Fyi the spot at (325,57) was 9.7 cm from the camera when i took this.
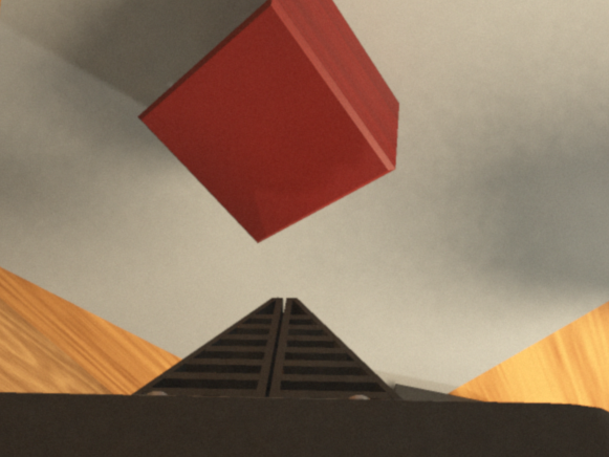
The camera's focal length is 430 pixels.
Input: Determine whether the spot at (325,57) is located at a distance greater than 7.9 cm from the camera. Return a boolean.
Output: true
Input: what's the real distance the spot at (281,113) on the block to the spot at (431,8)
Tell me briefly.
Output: Straight line: 6 cm.
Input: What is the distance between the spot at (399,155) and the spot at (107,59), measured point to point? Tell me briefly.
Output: 10.8 cm
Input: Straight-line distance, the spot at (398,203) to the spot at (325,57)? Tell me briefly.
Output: 7.9 cm
